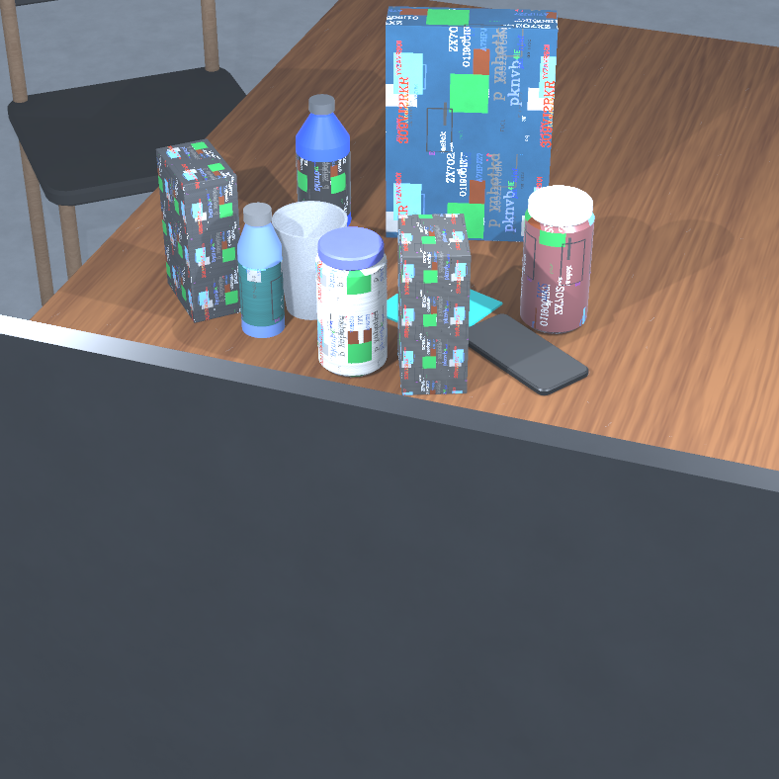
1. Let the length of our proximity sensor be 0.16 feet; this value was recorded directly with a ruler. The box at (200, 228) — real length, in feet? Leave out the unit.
0.6
